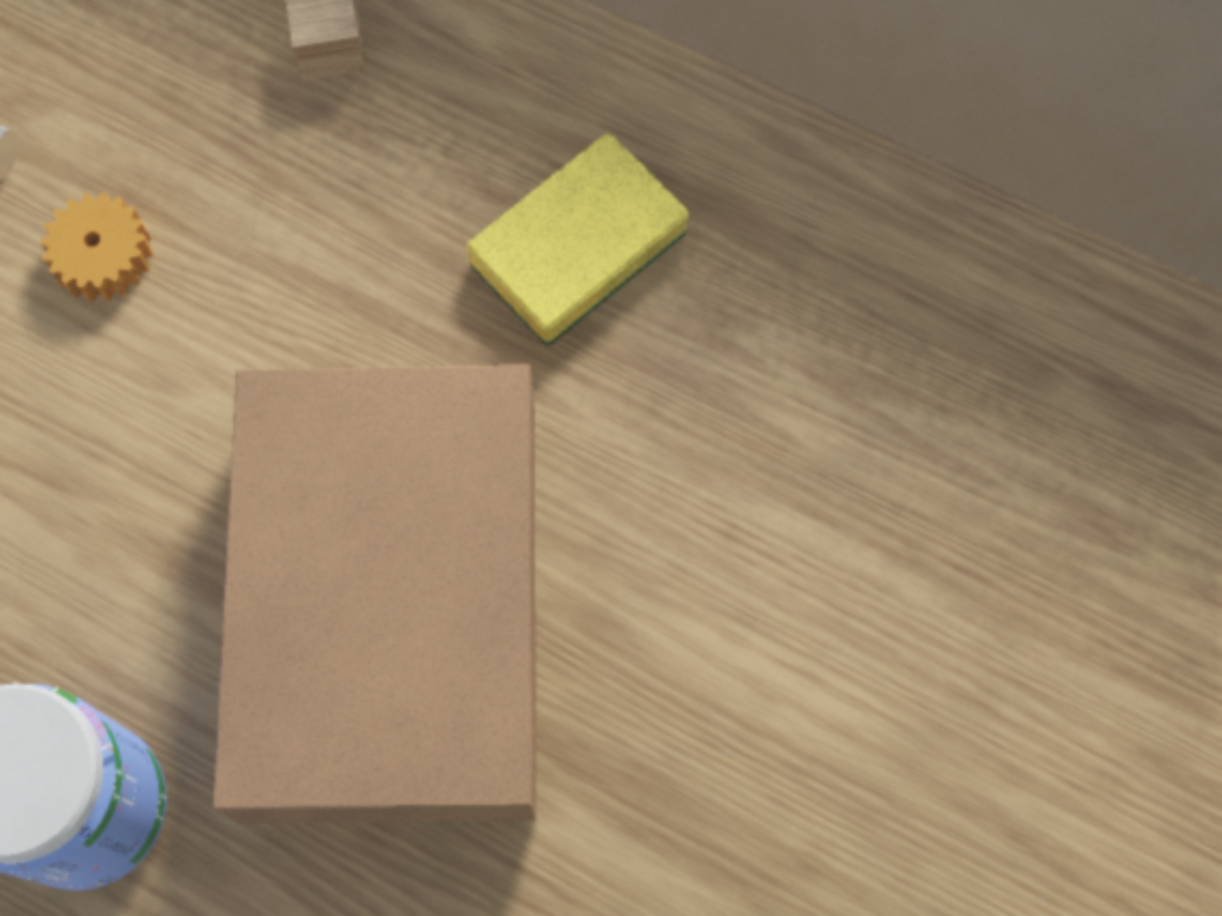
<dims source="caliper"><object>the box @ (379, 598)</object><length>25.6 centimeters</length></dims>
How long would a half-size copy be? 12.8 centimeters
